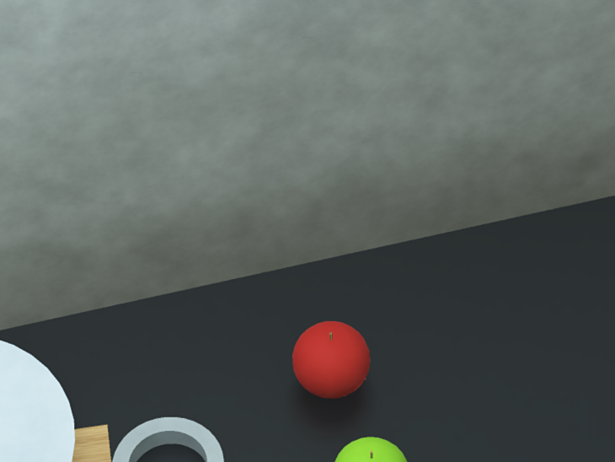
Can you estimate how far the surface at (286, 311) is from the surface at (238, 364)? about 0.08 metres
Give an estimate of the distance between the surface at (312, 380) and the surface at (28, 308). about 0.54 metres
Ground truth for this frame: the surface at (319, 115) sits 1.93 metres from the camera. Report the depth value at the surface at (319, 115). 1.93 metres
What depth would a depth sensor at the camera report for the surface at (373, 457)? about 1.57 metres
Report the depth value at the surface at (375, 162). about 2.02 metres
